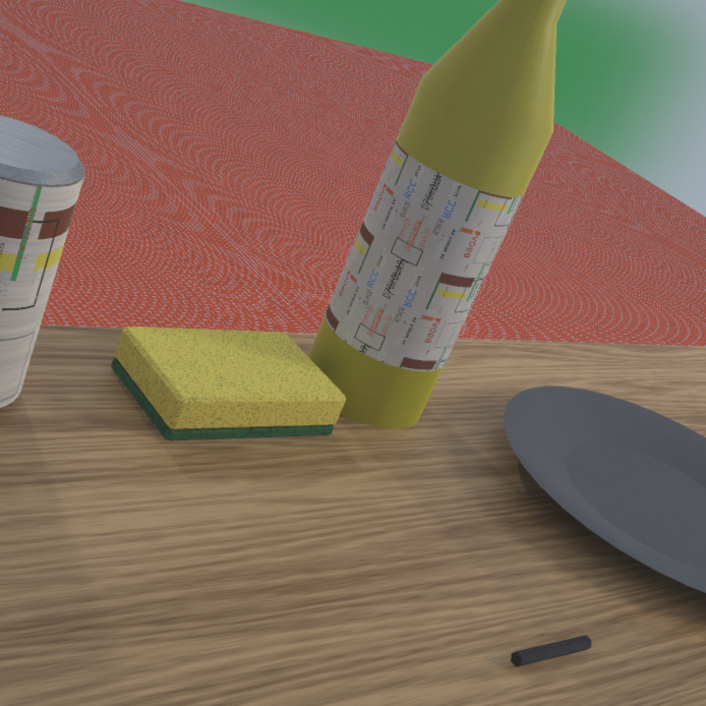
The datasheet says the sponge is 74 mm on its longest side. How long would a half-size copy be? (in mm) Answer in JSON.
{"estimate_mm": 37}
